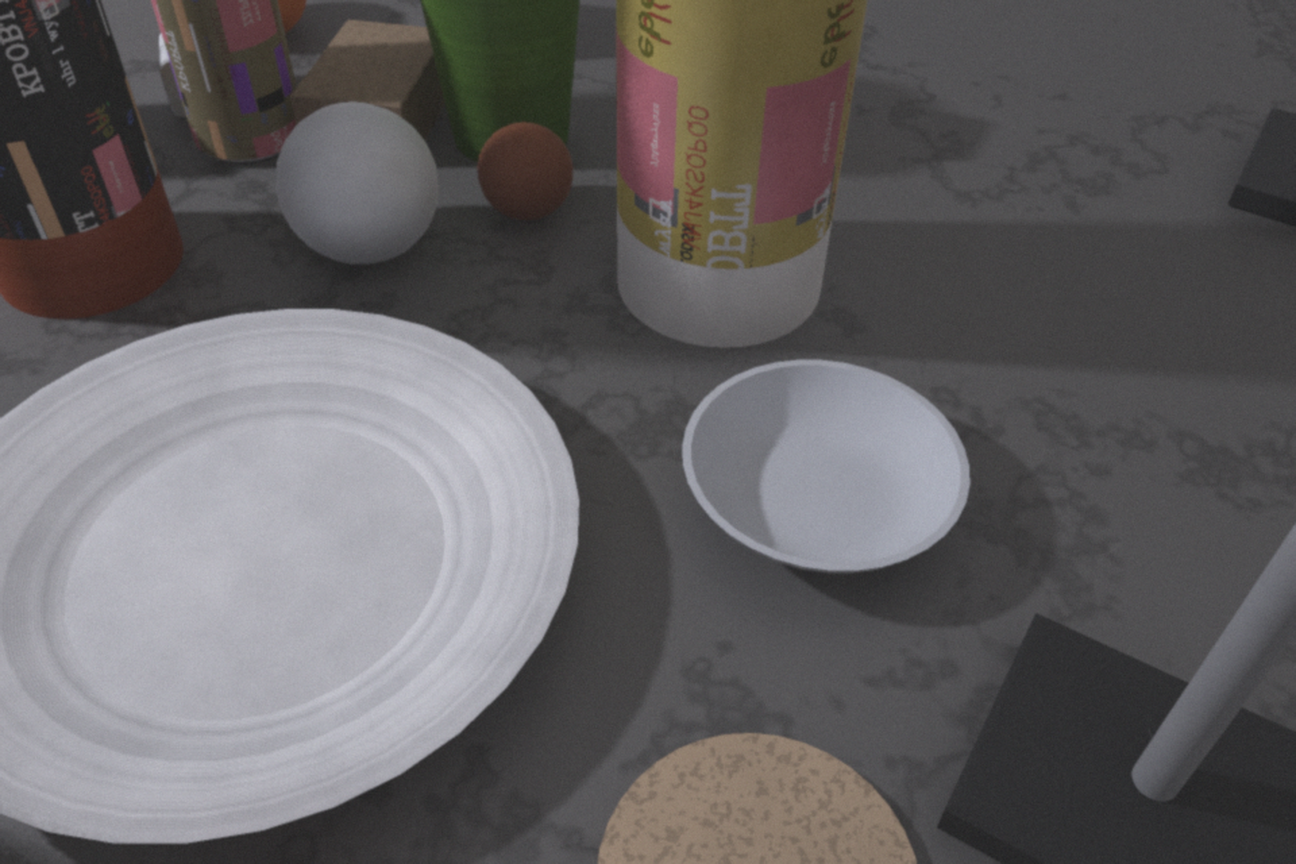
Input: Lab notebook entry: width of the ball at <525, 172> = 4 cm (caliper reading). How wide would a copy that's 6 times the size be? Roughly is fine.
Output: 24 cm
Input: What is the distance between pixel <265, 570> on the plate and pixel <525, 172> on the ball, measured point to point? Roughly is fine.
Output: 21 cm
